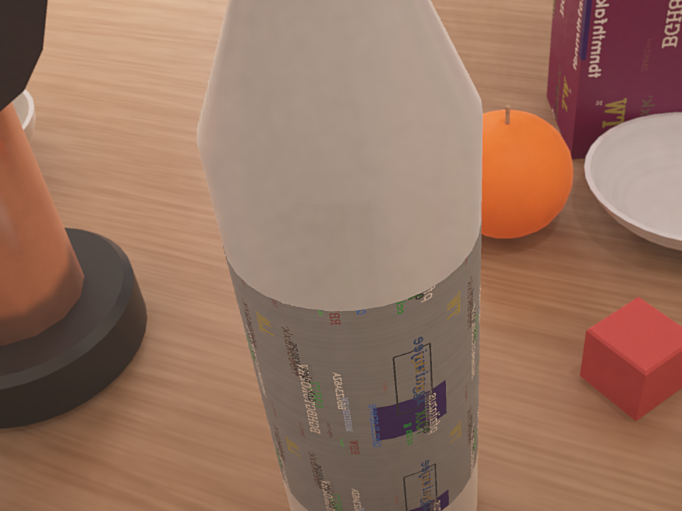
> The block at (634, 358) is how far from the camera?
0.346 meters
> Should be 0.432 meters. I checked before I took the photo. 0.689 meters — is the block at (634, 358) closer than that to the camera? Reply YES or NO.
YES
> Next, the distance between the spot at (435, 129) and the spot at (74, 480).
0.318 meters
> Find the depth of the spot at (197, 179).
0.66 meters
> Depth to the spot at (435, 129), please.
0.246 meters
